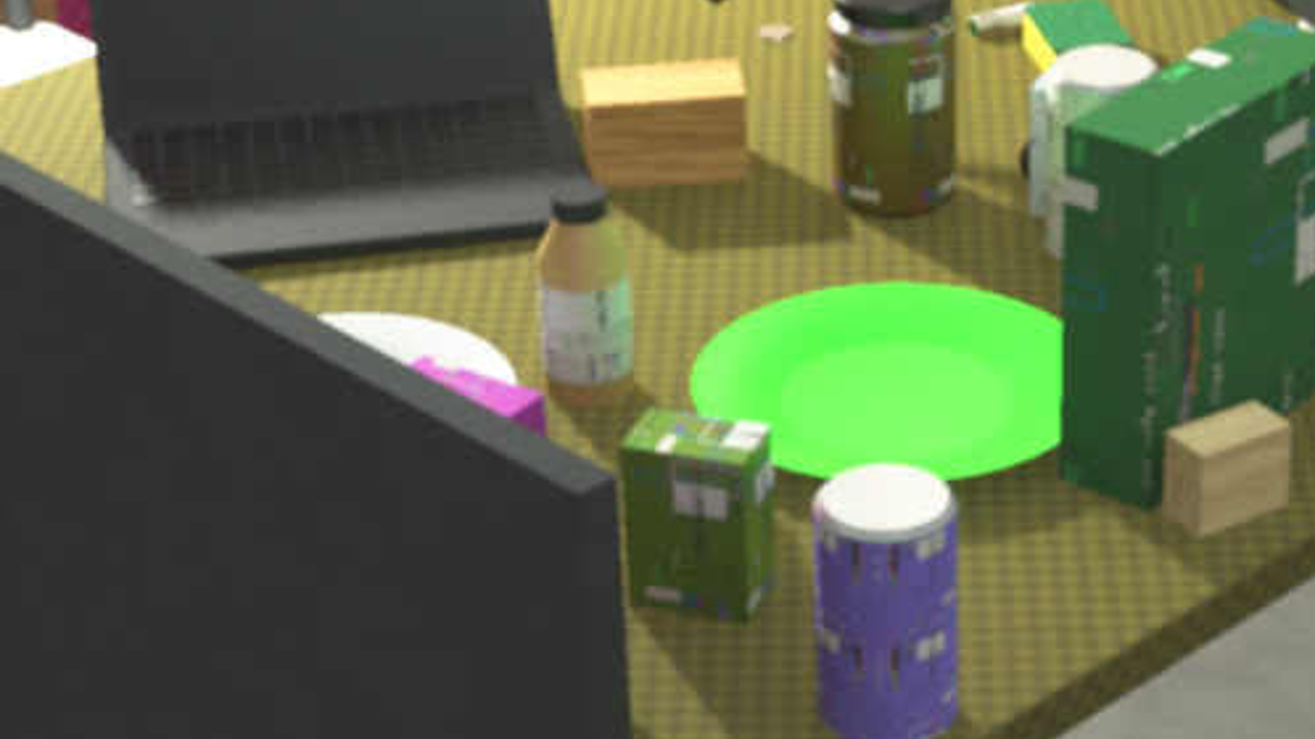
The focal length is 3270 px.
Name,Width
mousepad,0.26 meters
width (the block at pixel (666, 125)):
0.1 meters
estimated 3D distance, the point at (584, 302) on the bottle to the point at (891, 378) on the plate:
0.18 meters
